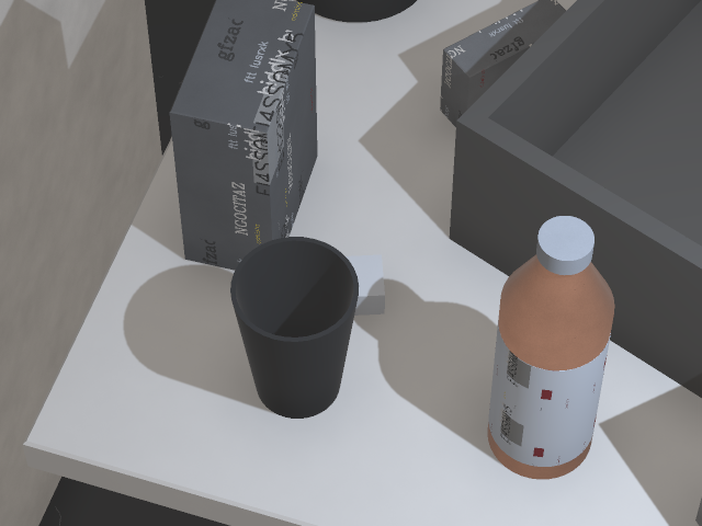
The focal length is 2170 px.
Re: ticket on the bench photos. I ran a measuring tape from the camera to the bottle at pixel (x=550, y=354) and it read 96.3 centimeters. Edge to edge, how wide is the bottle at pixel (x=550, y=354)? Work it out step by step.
Depth ≈ 96.3 cm (your figure)
Endpoints: (495, 341), (607, 353)
Size in pixels = sqrt((607 - 495)^2 + (353 - 341)^2) = 113 px
True size = depth * size in pixels / focal length = 96.3 * 113 / 2170 = 5.0 cm
